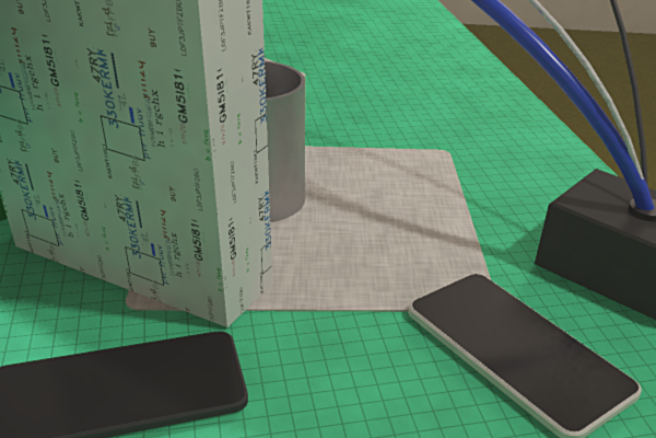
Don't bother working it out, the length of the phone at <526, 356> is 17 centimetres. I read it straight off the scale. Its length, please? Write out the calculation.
Actual size ≈ 17.0 cm, as given
No estimate is needed, so the answer is 17.0 cm.
